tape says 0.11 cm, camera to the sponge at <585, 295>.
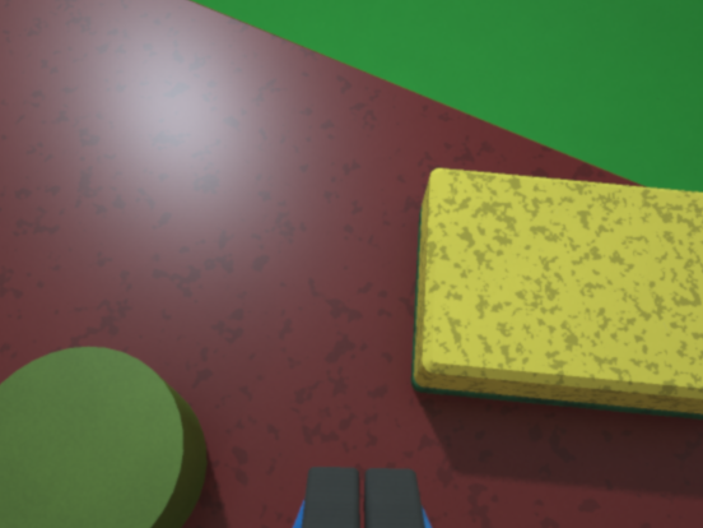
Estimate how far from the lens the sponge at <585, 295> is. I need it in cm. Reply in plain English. It looks closer to 15 cm, so I'd double-check that 0.11 cm.
